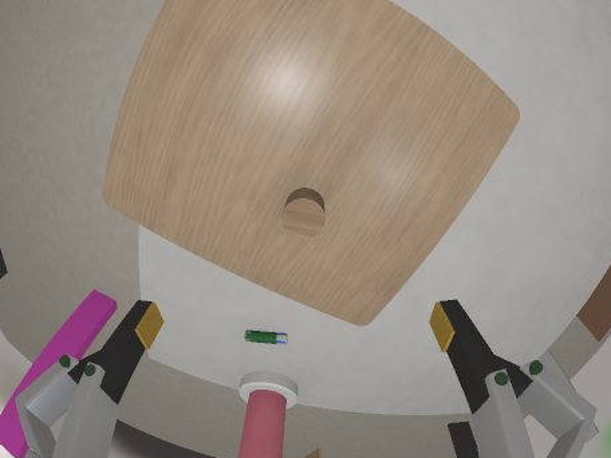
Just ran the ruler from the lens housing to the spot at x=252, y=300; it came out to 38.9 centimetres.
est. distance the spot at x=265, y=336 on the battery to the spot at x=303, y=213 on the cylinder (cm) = 23.5
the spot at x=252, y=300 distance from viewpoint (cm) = 38.9
